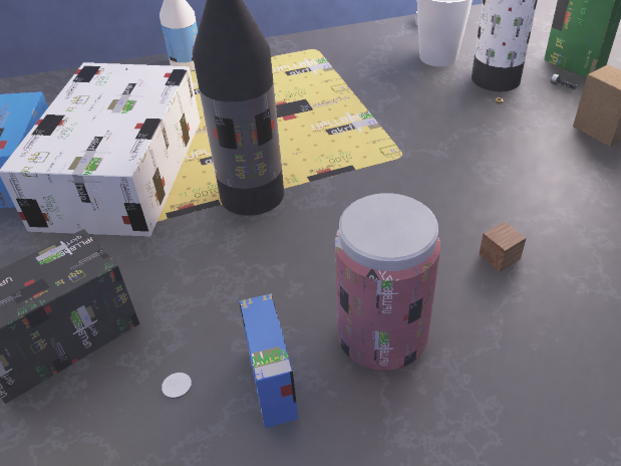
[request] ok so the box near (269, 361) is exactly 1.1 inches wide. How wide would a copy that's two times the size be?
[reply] 2.2 inches
